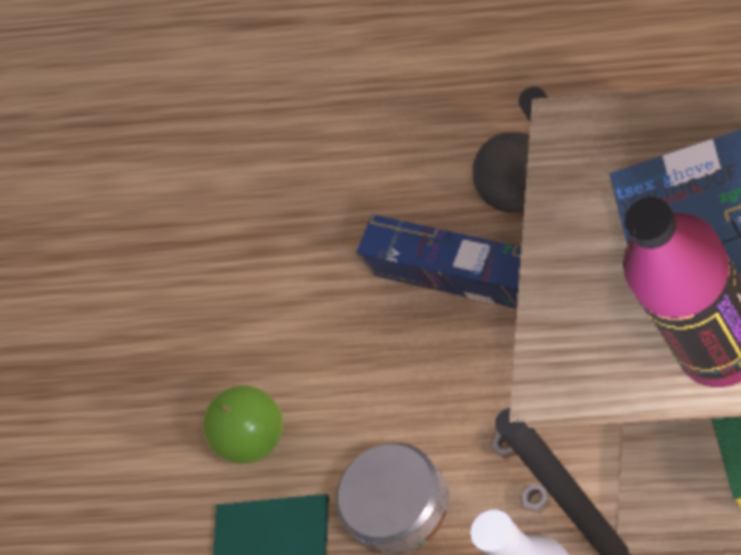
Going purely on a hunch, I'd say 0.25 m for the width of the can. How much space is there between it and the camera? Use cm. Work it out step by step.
True size: about 9.0 cm
Edge pixels: (354, 459), (431, 536)
Apparent size = sqrt((431 - 354)^2 + (536 - 459)^2) = 109 px
Focal length: about 2910 px
Depth = focal length * true size / apparent size = 2910 * 9.0 / 109 = 240.3 cm
